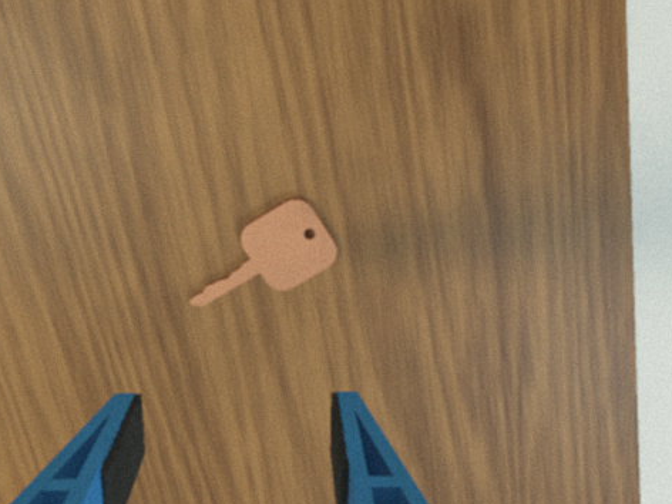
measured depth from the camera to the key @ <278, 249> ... 21.7 centimeters
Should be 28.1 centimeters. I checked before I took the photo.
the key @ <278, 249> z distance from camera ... 28.1 centimeters
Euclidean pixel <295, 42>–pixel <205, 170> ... 6.5 centimeters
